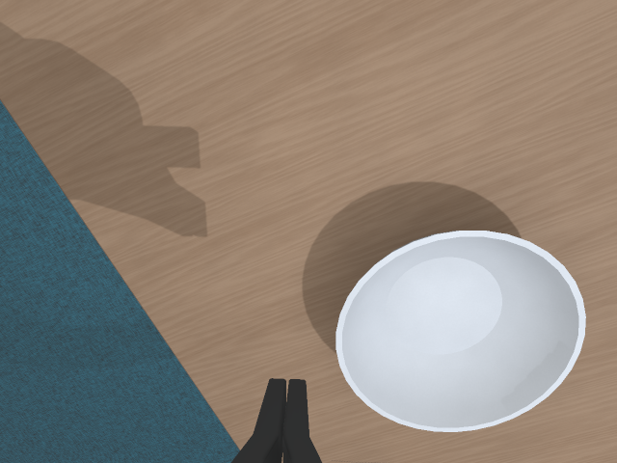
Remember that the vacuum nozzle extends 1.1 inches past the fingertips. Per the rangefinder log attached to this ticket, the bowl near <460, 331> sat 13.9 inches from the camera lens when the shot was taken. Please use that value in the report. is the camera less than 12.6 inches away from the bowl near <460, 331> No.
